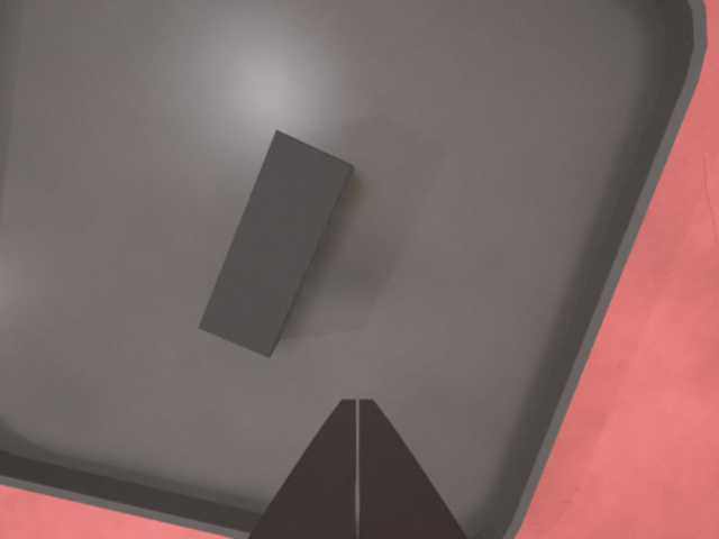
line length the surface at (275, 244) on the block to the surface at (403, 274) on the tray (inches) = 2.4
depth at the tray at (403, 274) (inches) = 7.1
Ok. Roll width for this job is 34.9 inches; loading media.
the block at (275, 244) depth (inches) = 6.1
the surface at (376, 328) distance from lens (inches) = 7.3
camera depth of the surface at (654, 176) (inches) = 6.3
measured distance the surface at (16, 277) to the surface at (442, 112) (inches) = 8.3
